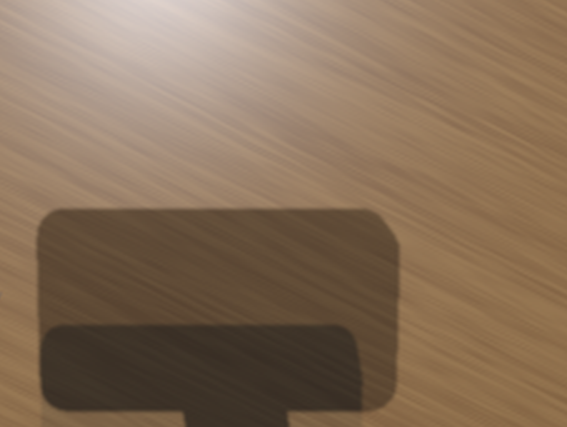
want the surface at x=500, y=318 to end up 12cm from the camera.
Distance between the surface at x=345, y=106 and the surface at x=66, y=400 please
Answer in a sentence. The Euclidean distance from the surface at x=345, y=106 to the surface at x=66, y=400 measures 7.3cm.
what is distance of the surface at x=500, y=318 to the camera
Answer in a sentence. The distance between the lens and the surface at x=500, y=318 is 15.4cm.
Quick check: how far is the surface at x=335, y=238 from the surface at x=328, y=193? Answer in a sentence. The vector from the surface at x=335, y=238 to the surface at x=328, y=193 has a length of 0.8cm.
